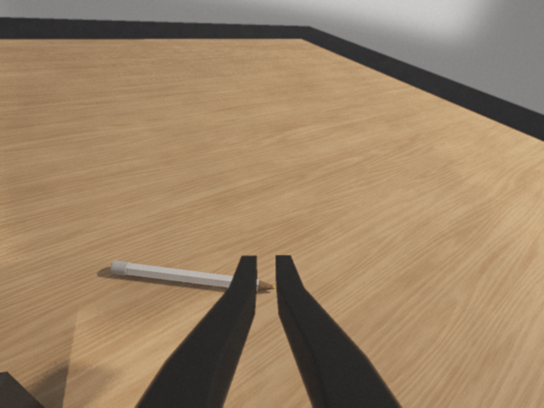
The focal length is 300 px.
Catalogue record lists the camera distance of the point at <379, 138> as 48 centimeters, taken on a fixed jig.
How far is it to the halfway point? 24 centimeters
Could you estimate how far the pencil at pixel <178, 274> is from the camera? about 22.3 centimeters
